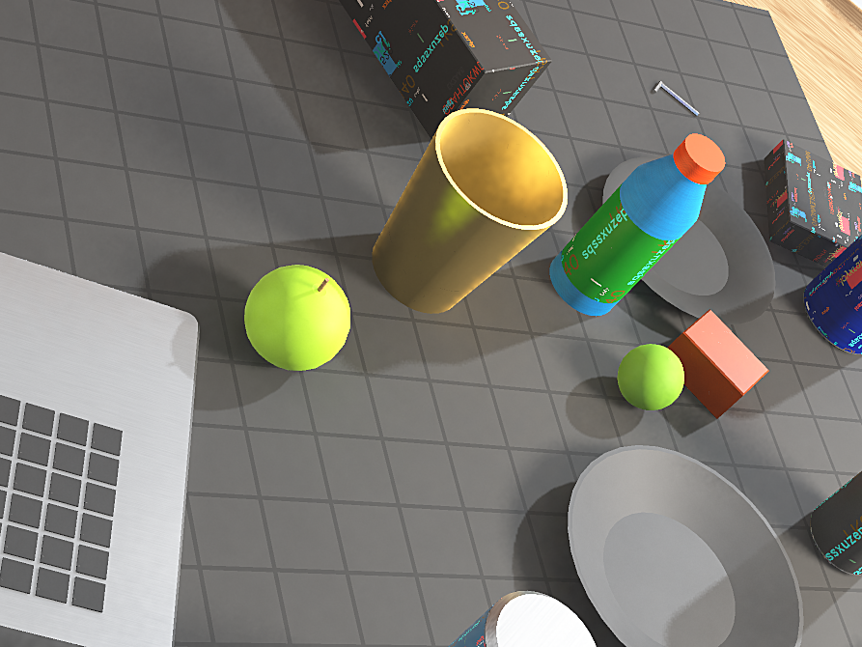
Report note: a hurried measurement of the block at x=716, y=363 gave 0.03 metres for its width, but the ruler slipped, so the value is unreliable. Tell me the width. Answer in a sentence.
The physical width of the block at x=716, y=363 comes out to 0.06 metres.

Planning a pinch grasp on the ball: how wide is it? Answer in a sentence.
The true width of the ball is 0.04 metres.

